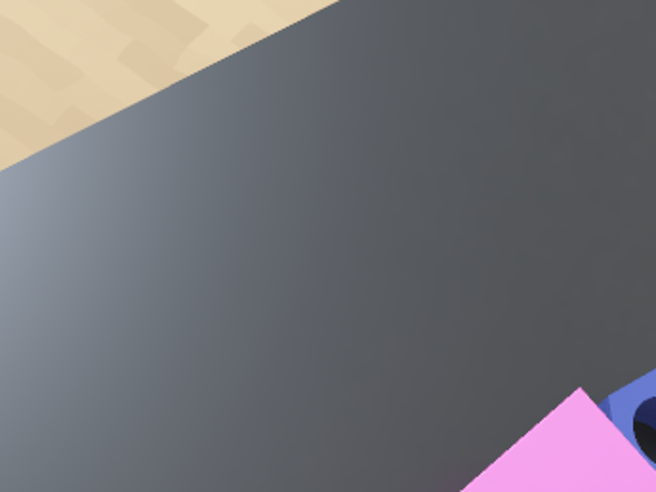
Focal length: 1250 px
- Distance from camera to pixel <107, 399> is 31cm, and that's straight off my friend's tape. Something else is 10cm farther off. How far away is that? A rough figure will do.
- That would be 41cm.
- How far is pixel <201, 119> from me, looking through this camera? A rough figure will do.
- That's 36cm.
